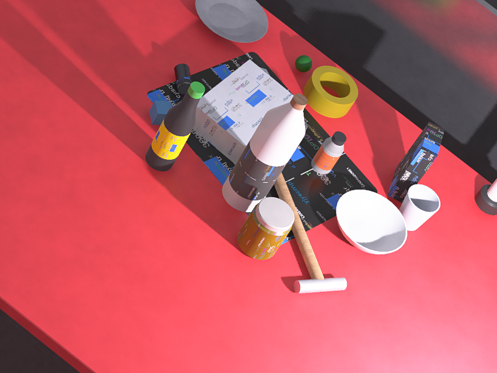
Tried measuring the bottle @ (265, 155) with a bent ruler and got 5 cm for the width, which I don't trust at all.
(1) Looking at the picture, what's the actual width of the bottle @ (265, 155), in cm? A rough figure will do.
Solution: 9
